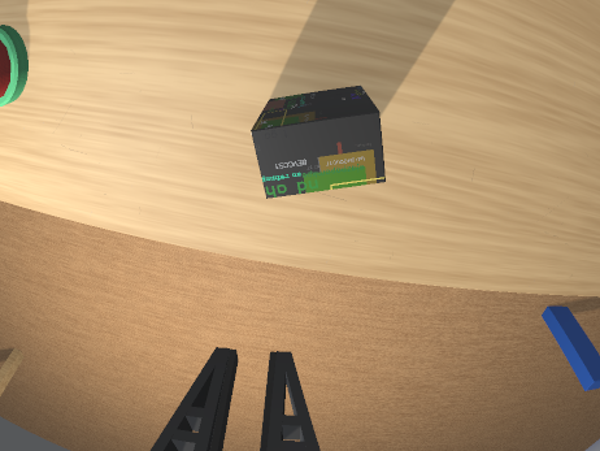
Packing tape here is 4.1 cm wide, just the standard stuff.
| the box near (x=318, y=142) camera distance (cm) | 21.7 |
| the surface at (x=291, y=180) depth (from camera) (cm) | 23.1 |
